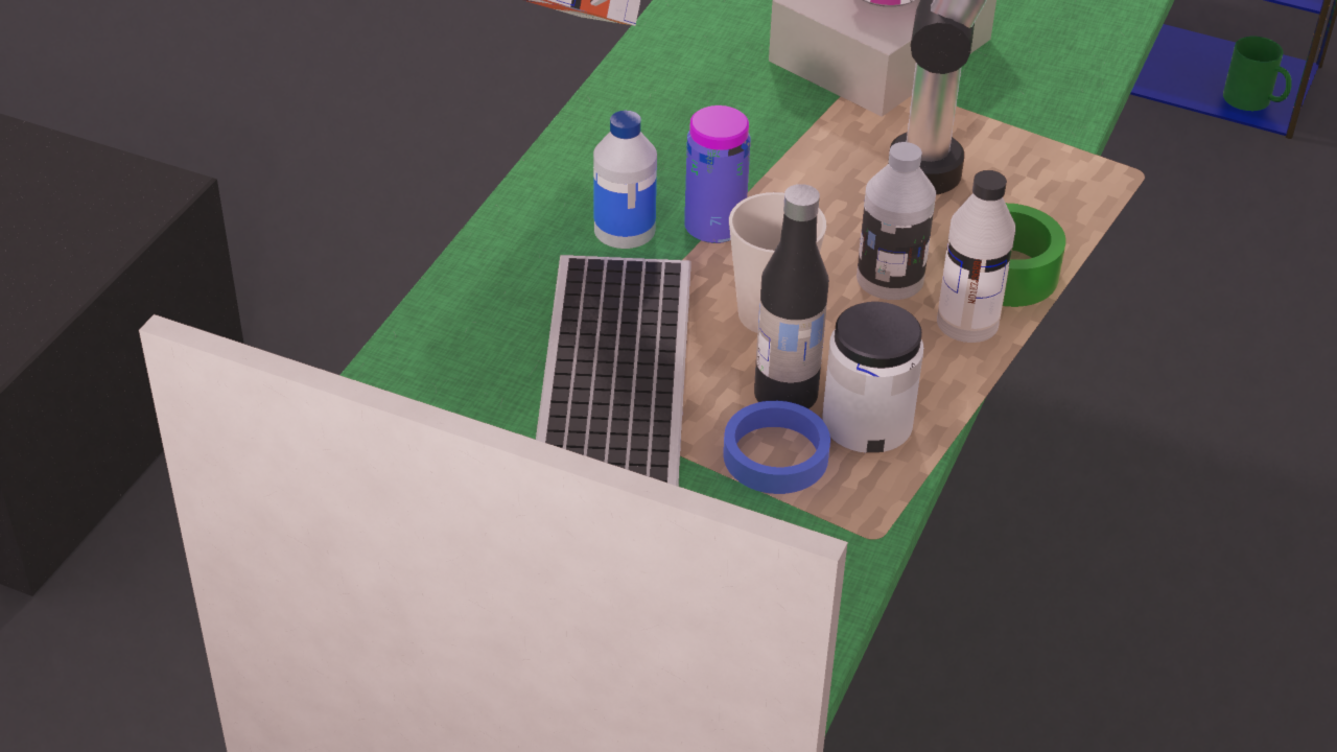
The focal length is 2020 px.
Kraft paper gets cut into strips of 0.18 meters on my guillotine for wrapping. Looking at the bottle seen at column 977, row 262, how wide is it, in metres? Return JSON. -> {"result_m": 0.06}
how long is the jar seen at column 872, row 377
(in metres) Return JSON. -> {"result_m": 0.14}
